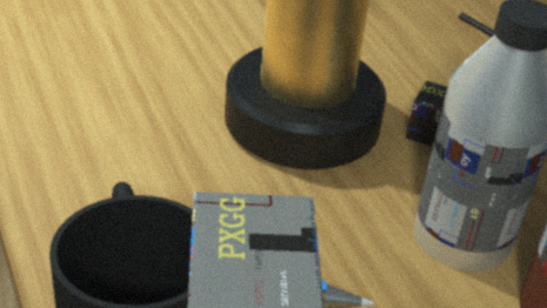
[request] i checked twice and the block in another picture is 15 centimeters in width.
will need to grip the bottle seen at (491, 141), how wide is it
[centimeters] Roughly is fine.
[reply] 6 centimeters.
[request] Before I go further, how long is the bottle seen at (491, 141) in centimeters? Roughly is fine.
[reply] 16 centimeters.
